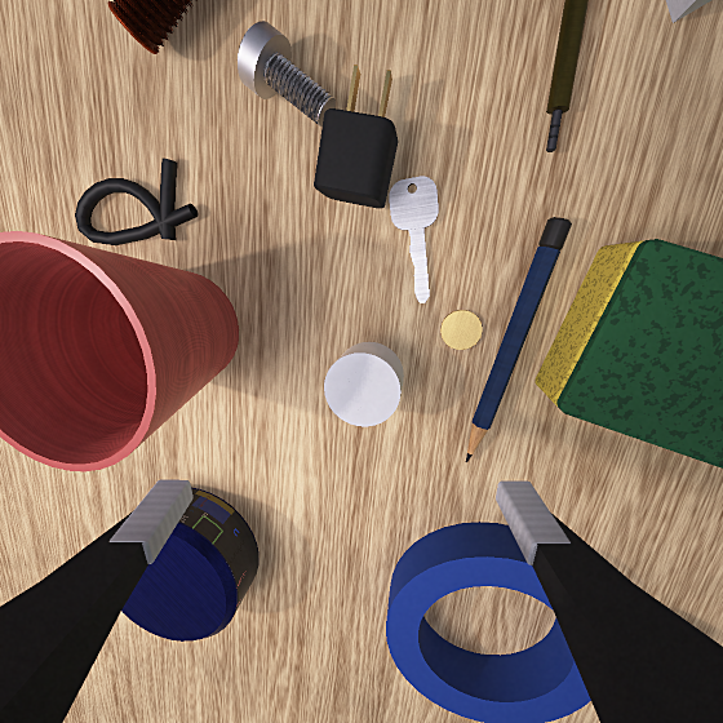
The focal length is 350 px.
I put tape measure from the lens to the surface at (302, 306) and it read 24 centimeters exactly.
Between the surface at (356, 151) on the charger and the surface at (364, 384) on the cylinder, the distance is 12.4 centimeters.
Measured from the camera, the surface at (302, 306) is 24 centimeters away.
